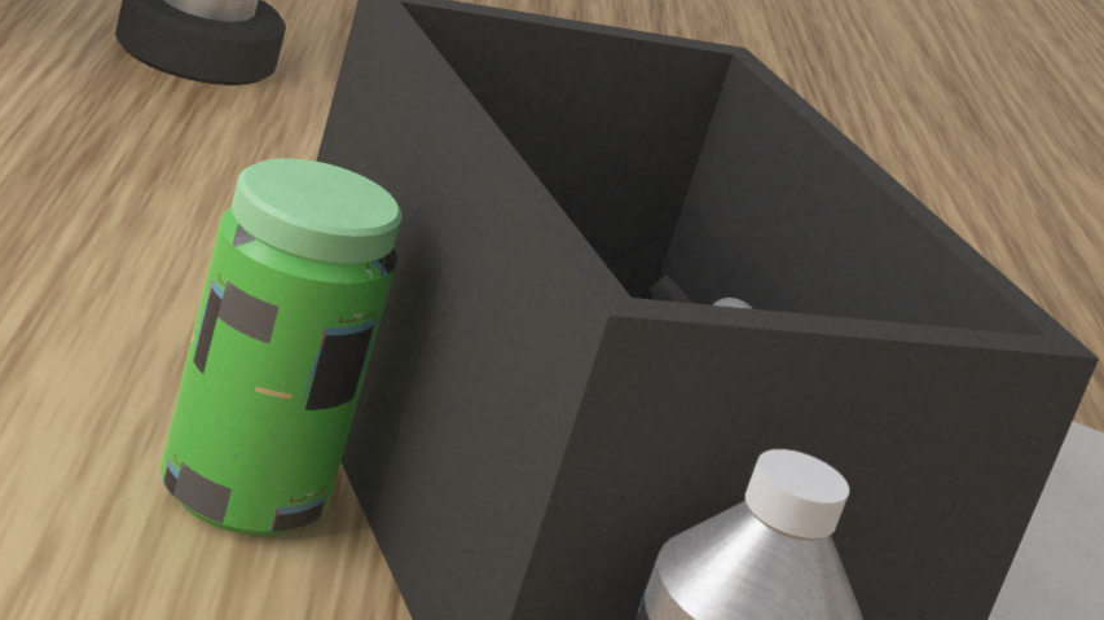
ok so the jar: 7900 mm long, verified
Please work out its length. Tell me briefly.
About 144 mm, going by the photo. Is 7900 mm a typo?
